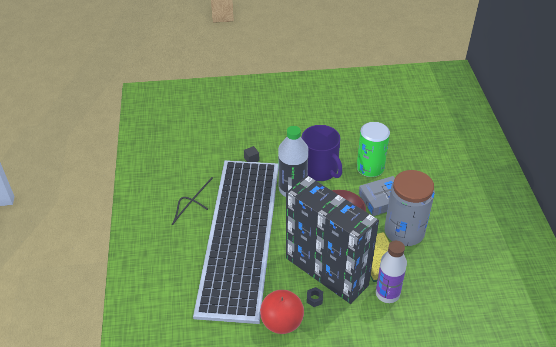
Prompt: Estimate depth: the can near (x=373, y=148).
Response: ~1.54 metres

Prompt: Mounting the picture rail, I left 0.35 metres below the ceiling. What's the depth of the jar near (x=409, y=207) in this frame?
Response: ~1.37 metres

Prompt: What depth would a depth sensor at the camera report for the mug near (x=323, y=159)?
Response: ~1.55 metres

